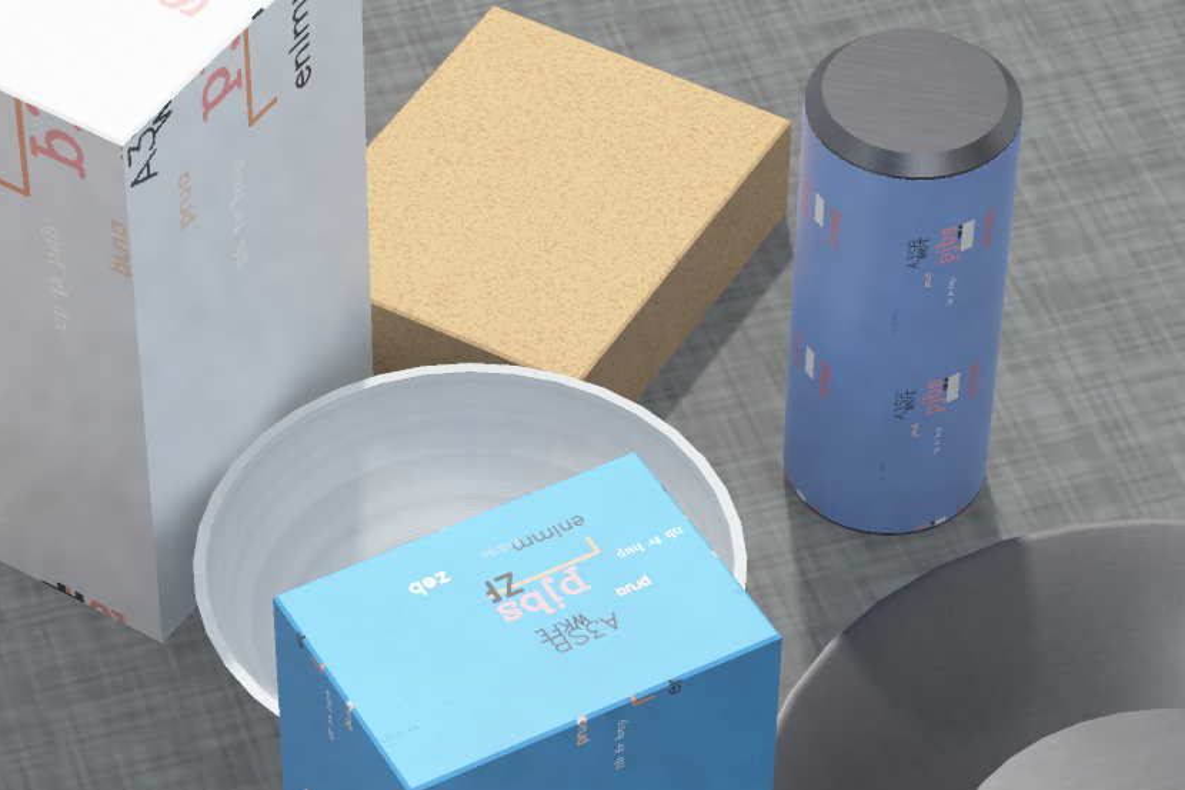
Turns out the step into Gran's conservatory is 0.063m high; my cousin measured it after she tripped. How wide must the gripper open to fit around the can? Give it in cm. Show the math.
Distance ≈ 119.4 cm
Edge pixels: (794, 271), (1003, 293)
Size in the image = √((1003 − 794)² + (293 − 271)²) = 210 px
Focal length ≈ 4810 px
Actual size = distance × size in the image / focal length = 119.4 × 210 / 4810 = 5.2 cm
